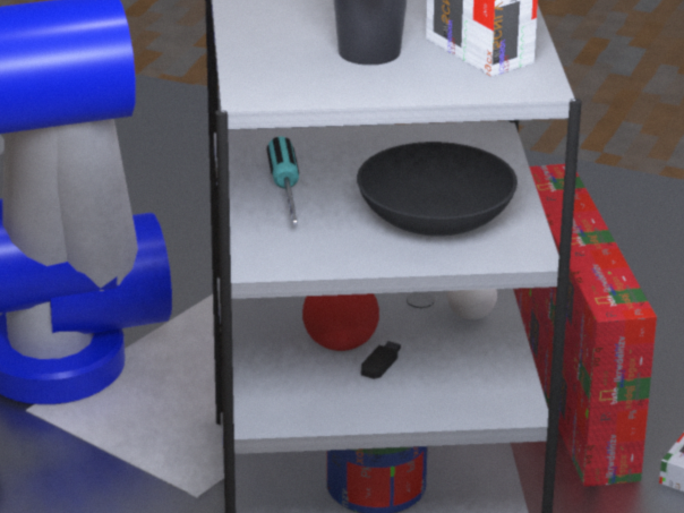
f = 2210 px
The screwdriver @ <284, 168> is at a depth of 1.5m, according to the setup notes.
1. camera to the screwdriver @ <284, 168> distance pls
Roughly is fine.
1.5m.
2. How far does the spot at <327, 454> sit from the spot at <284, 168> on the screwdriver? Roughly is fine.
Around 0.2m.
